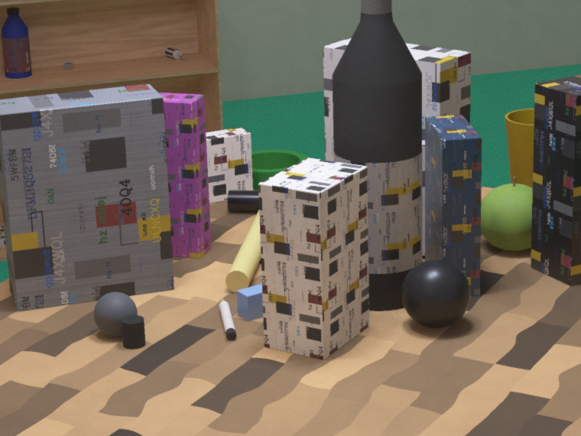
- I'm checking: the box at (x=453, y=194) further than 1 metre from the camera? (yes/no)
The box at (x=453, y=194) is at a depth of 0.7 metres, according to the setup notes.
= no
